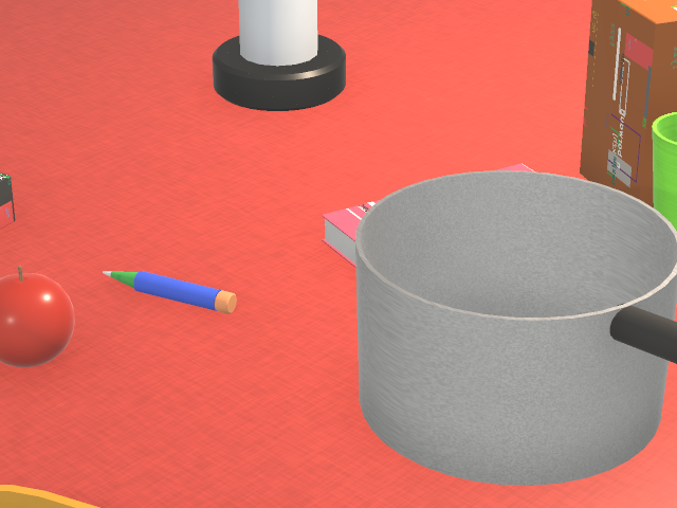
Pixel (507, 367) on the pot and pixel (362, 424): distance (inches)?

5.3 inches

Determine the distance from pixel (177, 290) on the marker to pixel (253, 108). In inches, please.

14.1 inches

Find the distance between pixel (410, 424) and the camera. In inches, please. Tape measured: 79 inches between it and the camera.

79 inches

